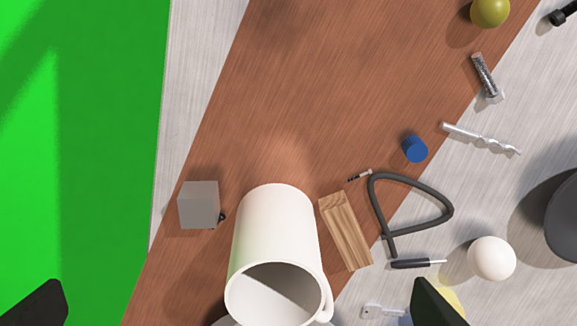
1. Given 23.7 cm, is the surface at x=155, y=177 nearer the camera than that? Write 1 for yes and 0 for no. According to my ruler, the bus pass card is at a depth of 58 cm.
0
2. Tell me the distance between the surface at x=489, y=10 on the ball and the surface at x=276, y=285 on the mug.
About 27.4 cm, straight-line.
